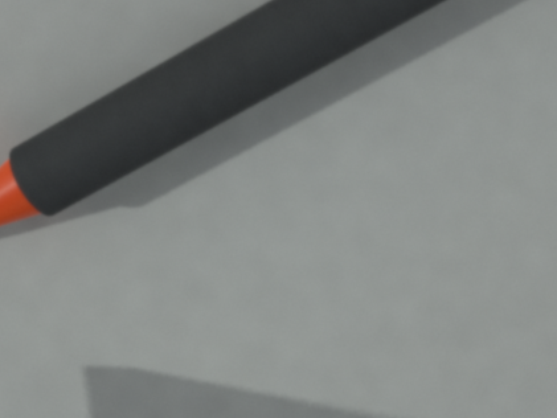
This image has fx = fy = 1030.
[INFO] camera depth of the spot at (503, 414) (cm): 13.7
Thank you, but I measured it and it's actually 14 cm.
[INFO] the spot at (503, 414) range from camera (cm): 14
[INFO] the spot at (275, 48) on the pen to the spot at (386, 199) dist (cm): 2.7
